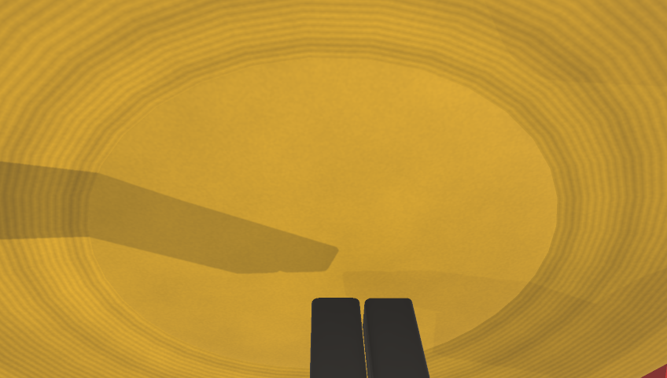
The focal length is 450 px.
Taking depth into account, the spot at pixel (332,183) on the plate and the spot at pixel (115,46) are 4.6 centimeters apart.
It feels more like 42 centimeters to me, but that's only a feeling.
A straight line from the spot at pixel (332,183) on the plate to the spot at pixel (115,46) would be 4.6 centimeters long.
